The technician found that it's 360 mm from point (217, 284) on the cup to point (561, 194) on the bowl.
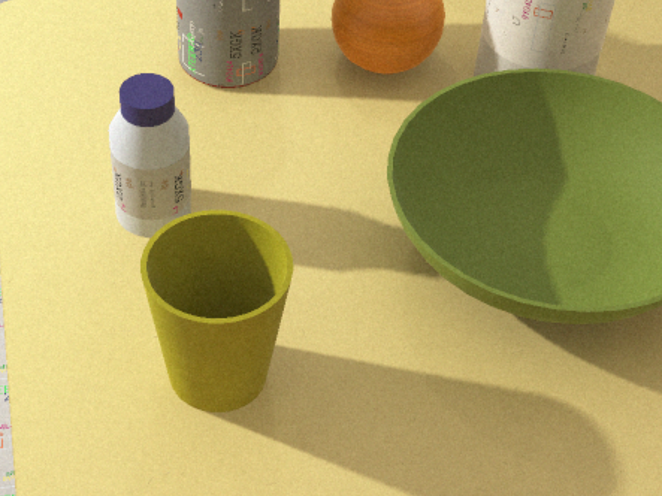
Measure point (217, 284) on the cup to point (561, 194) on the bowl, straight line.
360 mm.
